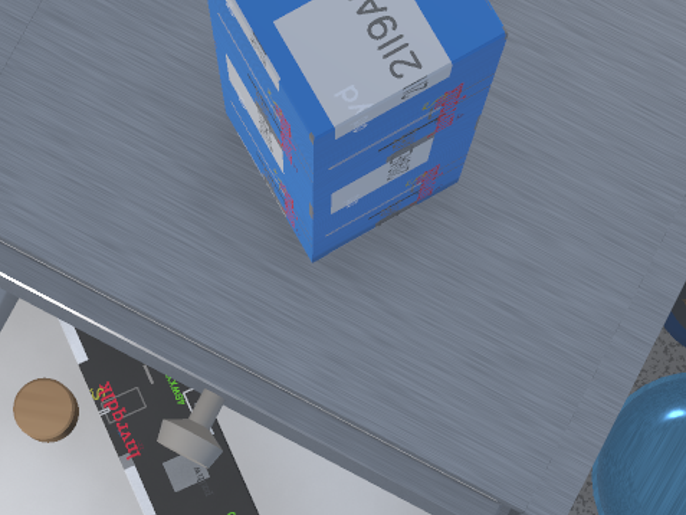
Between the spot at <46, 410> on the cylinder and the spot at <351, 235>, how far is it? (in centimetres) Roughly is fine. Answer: About 22 cm, straight-line.
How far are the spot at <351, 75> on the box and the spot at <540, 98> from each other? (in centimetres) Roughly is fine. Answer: 23 cm or so.
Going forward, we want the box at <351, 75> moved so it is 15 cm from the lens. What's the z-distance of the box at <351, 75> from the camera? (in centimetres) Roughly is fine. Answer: Looks like 62 cm.
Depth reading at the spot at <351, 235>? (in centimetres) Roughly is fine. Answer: The depth is 81 cm.
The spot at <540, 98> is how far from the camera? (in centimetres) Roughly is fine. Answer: Maybe 84 cm.
